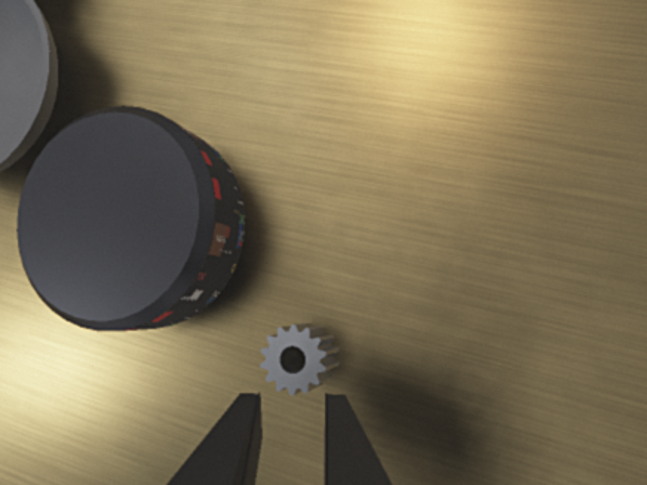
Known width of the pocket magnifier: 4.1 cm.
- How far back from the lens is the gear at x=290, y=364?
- 19.8 cm.
